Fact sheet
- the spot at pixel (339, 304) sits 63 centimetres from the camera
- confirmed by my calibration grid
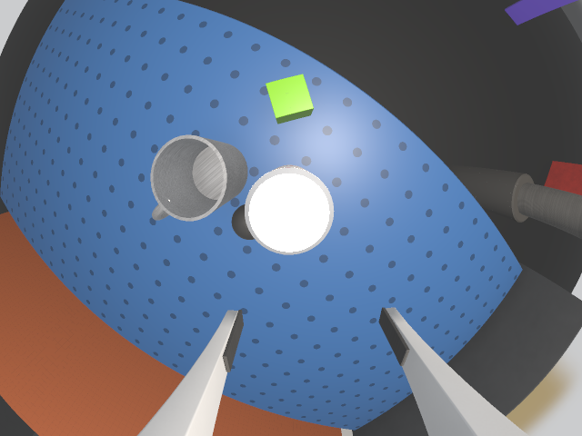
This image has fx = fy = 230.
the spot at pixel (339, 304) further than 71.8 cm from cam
nope

